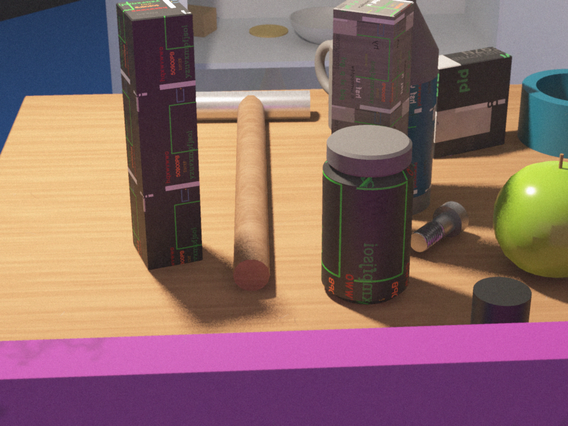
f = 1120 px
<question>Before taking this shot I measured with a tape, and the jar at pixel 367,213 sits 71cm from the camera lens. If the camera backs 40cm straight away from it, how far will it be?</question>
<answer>111cm</answer>
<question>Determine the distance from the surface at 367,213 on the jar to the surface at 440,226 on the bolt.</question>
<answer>12cm</answer>
